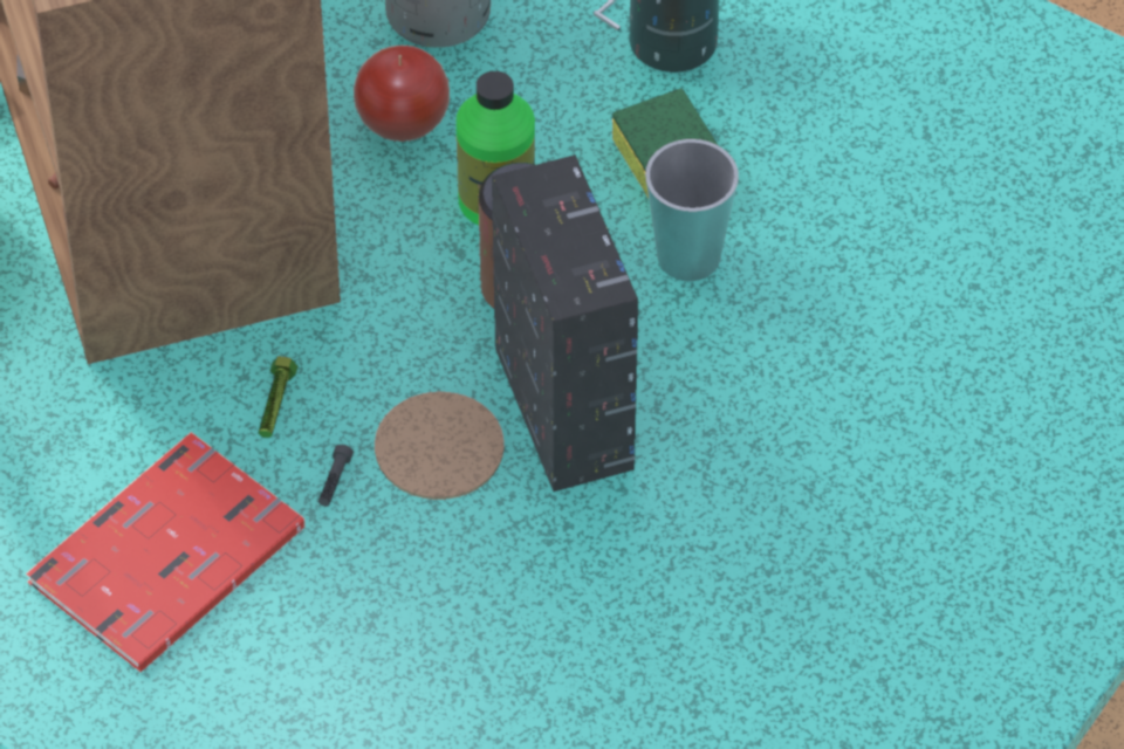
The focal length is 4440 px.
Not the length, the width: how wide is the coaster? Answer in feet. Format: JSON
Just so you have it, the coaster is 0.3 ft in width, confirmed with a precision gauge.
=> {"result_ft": 0.3}
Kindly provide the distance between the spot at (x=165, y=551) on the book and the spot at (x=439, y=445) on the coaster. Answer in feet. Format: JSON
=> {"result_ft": 0.7}
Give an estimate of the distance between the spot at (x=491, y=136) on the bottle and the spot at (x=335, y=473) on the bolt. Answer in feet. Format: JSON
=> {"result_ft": 0.9}
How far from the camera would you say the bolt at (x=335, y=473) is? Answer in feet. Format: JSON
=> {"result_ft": 10.4}
